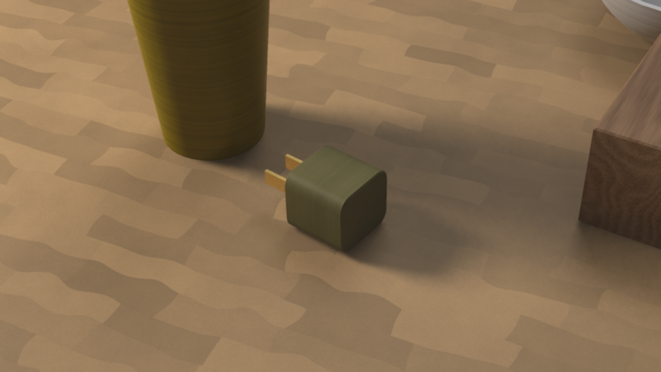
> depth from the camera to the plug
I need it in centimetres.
39.8 cm
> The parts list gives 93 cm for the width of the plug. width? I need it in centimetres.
About 4.3 cm, going by the photo. Is 93 cm a typo?
